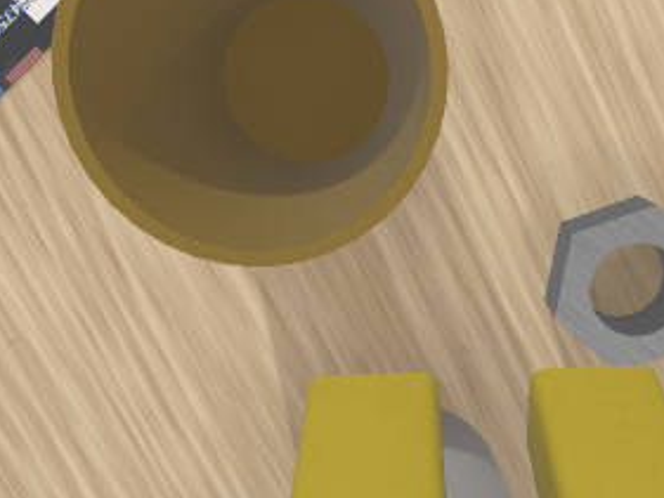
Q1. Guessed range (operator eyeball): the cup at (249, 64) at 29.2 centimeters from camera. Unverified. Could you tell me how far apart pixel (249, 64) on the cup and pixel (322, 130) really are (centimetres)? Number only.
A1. 2.5

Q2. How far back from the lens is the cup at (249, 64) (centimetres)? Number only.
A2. 22.9

